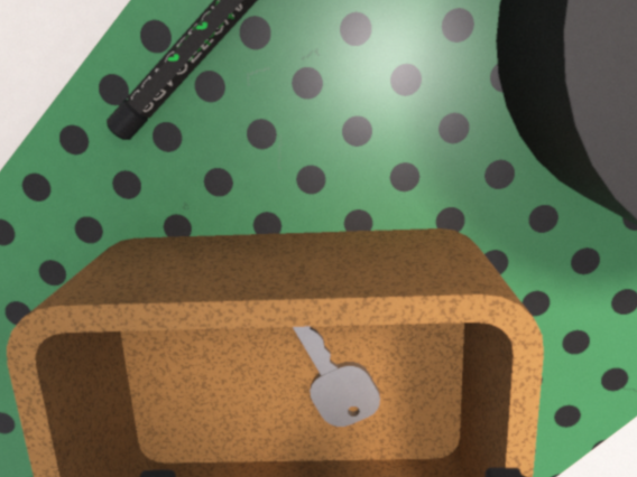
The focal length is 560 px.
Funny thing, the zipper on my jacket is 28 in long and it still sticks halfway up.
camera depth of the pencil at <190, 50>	5.9 in
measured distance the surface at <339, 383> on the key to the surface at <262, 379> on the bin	1 in
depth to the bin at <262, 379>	7.3 in
